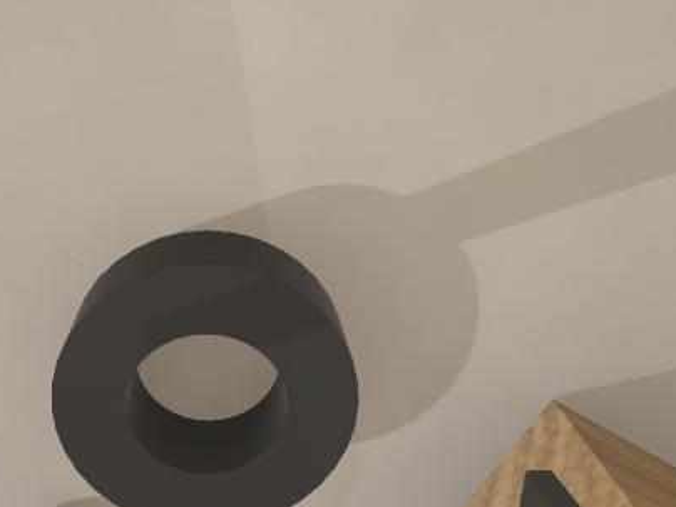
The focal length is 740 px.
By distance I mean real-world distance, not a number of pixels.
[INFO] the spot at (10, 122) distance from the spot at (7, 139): 0.3 centimetres.
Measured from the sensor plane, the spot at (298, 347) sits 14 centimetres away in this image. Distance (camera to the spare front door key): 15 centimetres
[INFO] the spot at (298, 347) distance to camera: 14 centimetres.
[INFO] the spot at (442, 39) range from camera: 14.2 centimetres.
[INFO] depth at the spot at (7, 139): 13.6 centimetres.
